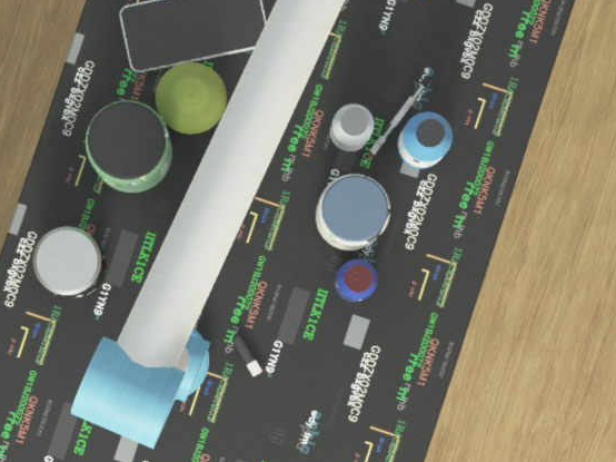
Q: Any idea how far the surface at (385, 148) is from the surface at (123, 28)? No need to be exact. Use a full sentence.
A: The segment joining the surface at (385, 148) and the surface at (123, 28) has a length of 1 ft.
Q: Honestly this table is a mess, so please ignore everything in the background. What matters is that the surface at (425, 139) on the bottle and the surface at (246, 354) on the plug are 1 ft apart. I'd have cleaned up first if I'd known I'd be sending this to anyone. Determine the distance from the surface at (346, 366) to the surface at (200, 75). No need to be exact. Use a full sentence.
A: From the surface at (346, 366) to the surface at (200, 75) it is 1 ft.
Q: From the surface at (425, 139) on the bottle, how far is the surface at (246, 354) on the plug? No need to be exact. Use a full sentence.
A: The 3D distance between the surface at (425, 139) on the bottle and the surface at (246, 354) on the plug comes to 1 ft.
